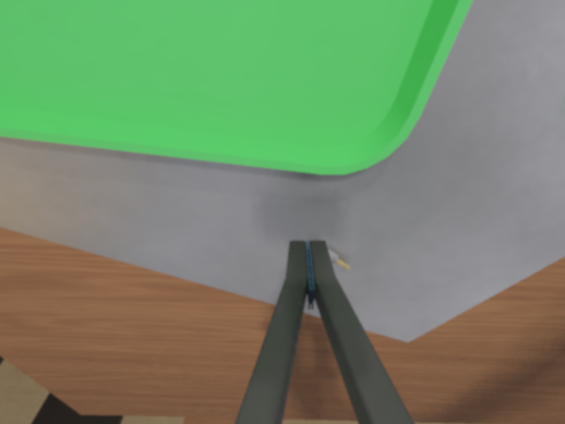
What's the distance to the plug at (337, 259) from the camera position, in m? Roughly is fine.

0.22

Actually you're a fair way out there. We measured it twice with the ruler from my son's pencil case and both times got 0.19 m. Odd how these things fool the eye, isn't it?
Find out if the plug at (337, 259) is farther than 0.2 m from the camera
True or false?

False.

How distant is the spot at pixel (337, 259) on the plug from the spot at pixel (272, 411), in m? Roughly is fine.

0.12

